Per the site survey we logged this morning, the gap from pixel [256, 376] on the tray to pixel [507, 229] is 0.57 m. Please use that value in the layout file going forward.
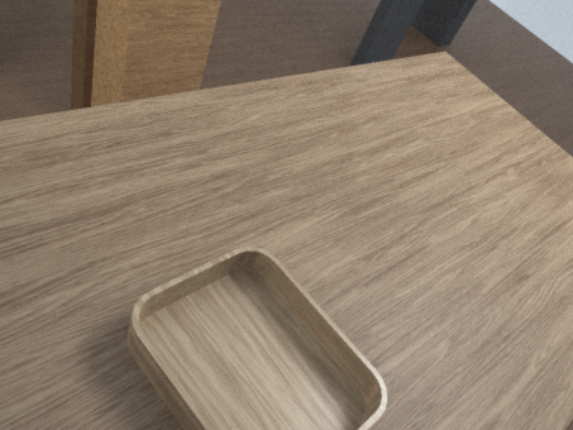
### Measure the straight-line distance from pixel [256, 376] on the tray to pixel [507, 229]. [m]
Based on your figure, 0.57 m.

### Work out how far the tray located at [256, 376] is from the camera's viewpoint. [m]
Depth: 0.521 m.

